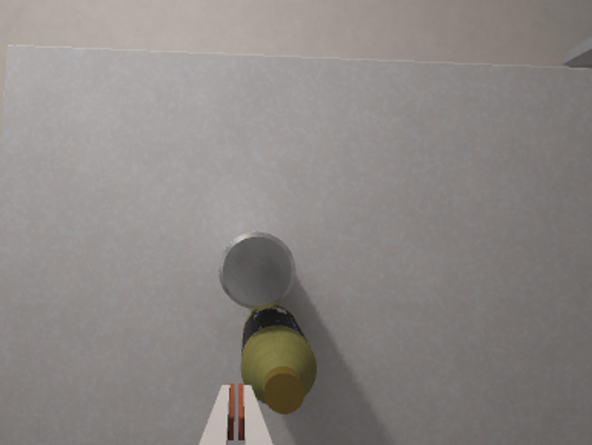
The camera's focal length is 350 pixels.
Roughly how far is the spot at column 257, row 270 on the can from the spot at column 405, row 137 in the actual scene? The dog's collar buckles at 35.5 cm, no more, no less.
The distance is about 26 cm.
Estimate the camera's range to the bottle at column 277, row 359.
About 27.8 cm from the camera.
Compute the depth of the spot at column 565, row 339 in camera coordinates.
The depth is 46 cm.
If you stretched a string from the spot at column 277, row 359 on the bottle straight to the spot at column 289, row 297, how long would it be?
It comes to 13.9 cm.
